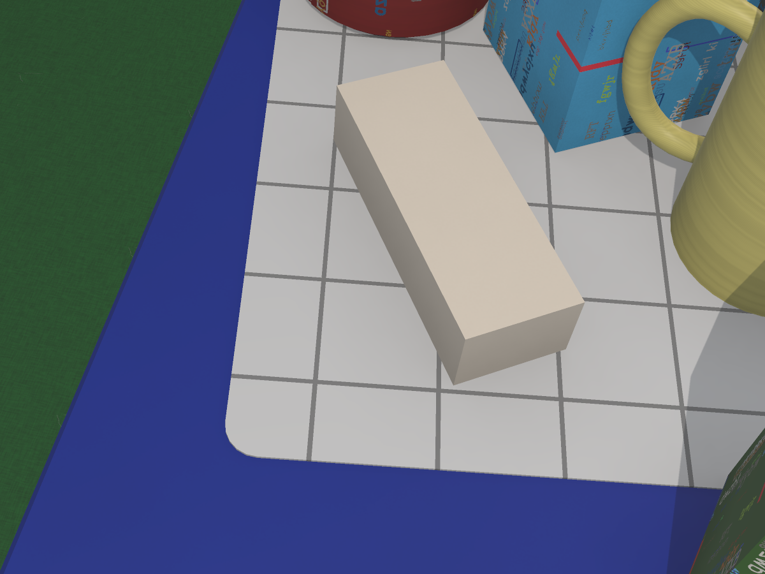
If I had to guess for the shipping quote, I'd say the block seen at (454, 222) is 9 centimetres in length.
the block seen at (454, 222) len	11 centimetres
